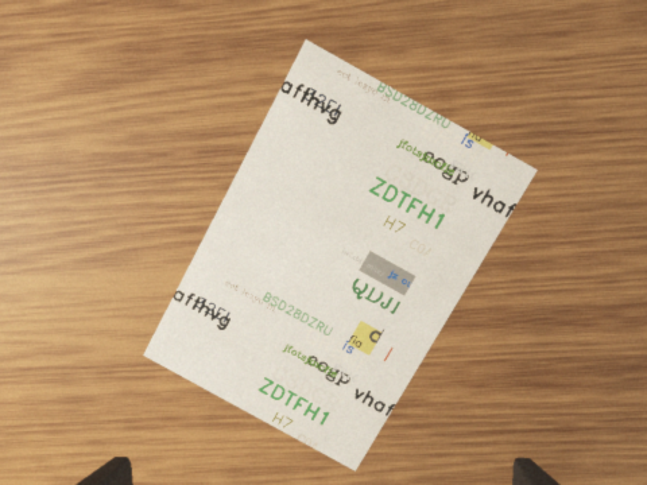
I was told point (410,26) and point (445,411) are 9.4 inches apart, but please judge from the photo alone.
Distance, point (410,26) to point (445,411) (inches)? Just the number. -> 12.4
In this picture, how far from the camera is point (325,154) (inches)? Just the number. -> 15
